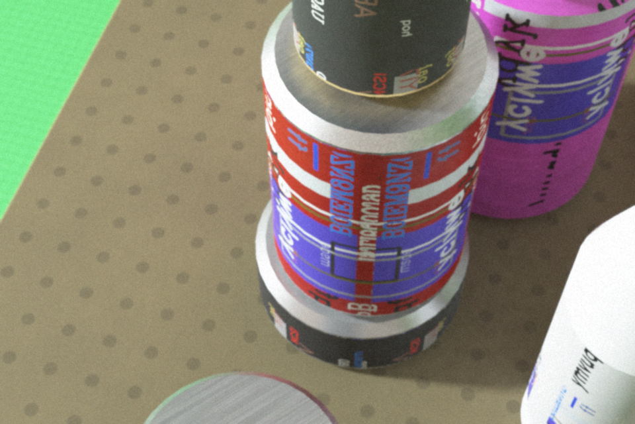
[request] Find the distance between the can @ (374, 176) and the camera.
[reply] approximately 325 millimetres
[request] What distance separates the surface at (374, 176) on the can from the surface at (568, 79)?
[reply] approximately 104 millimetres
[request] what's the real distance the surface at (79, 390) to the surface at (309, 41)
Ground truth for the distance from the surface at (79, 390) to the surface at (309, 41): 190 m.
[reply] About 190 millimetres, going by the photo. Is 190 m a typo?
